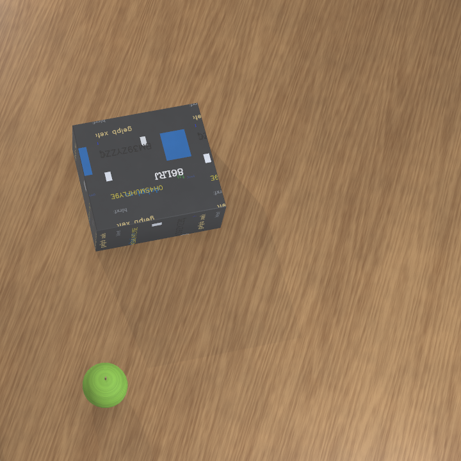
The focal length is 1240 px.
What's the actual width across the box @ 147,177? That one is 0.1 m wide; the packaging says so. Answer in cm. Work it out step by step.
True size ~ 10.0 cm (as stated)
Answer: 10.0 cm
